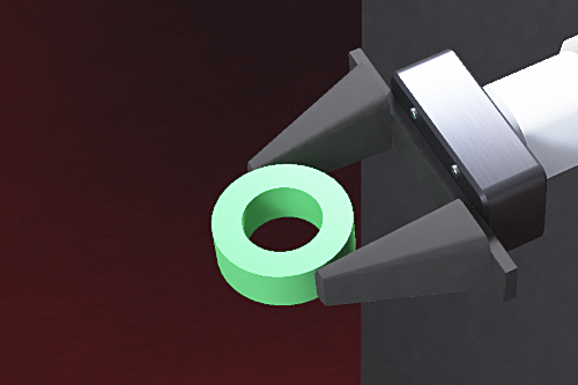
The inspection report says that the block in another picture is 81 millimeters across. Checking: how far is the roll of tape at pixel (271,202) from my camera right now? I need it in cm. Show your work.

Actual size: about 5.4 cm
Opposite edges: (216, 246), (352, 223)
Apparent size = sqrt((352 - 216)^2 + (246 - 223)^2) = 138 px
Focal length: about 1880 px
Depth = focal length * actual size / apparent size = 1880 * 5.4 / 138 = 73.6 cm
